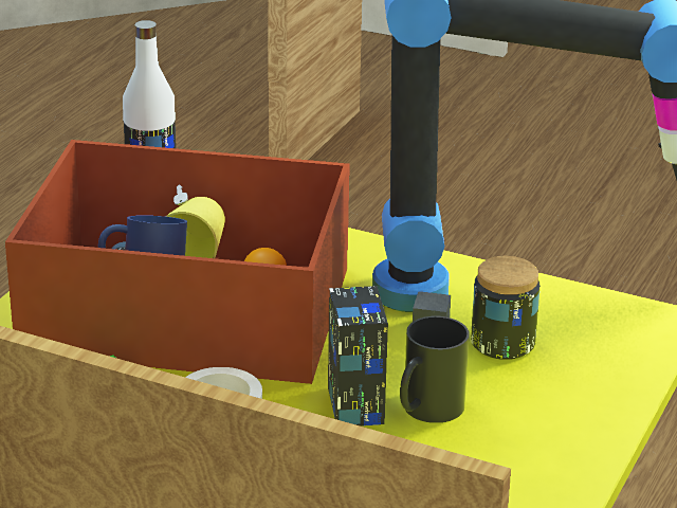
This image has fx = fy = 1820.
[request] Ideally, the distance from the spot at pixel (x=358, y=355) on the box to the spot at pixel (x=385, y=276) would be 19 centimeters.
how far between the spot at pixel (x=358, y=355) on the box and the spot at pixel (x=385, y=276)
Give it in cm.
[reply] 32 centimeters
